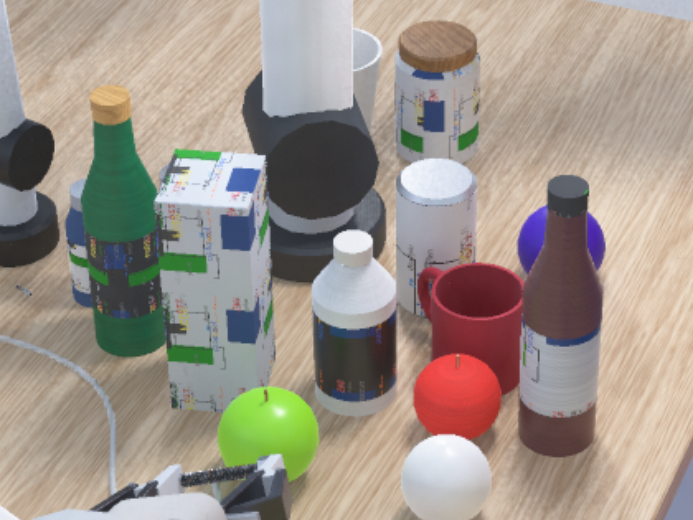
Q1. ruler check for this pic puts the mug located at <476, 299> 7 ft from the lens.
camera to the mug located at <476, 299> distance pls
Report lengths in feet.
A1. 7 ft, going by the figure you gave.

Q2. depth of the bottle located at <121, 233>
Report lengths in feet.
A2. The depth is 6.8 ft.

